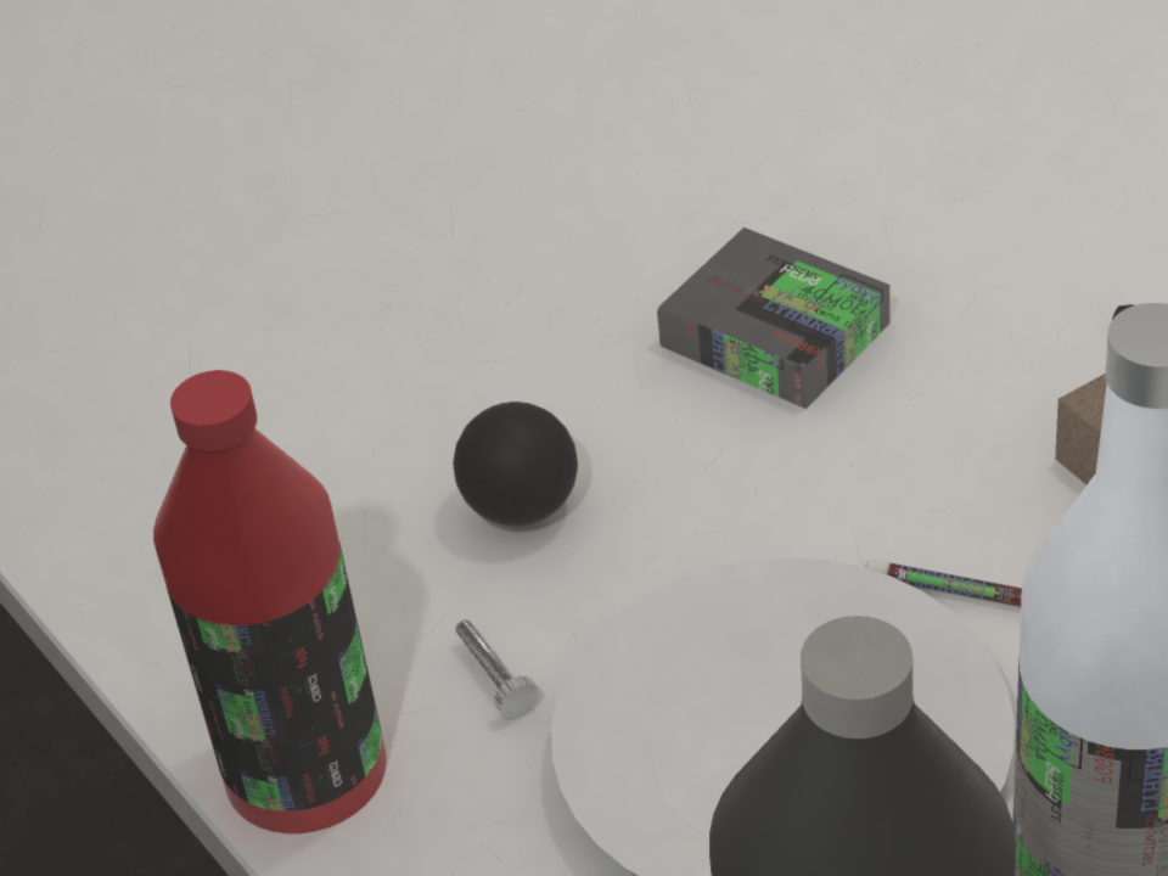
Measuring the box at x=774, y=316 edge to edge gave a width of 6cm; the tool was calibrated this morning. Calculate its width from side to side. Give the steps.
Real size ≈ 6.0 cm, as given
There's nothing to calculate: the width is 6.0 cm.
